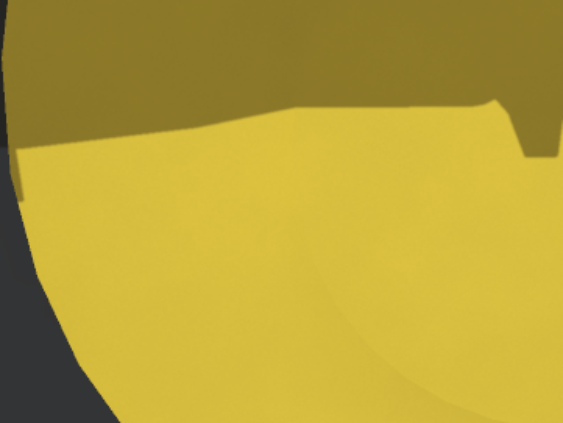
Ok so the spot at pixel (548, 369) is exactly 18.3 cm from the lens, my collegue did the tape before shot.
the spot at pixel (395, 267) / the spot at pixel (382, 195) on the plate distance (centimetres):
1.8
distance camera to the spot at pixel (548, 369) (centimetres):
18.3
